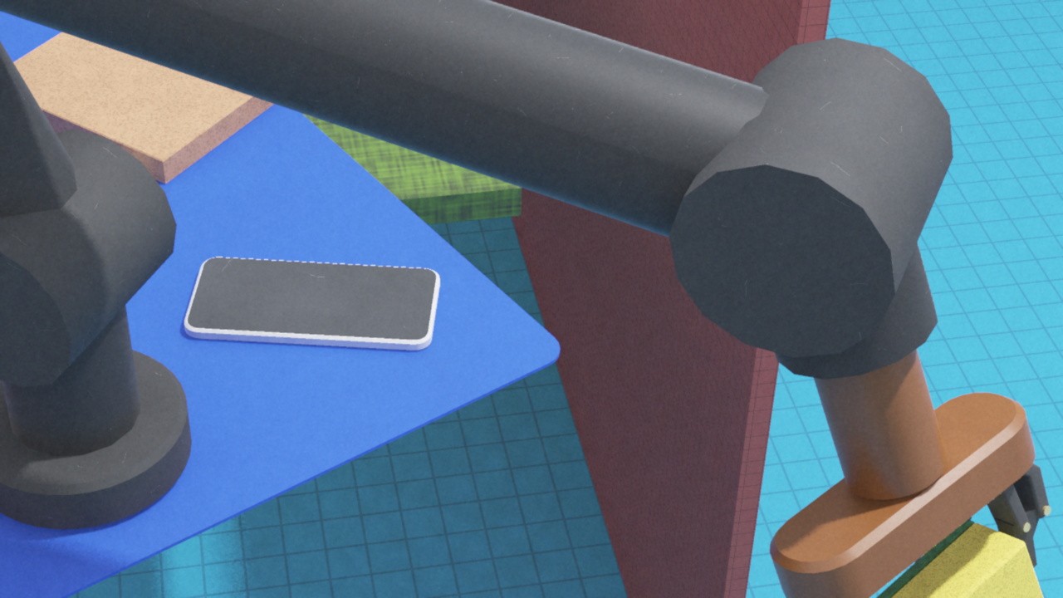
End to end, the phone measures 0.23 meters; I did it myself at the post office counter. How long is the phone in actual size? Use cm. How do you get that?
Physical size ≈ 23.0 cm (your figure)
So the length is 23.0 cm.
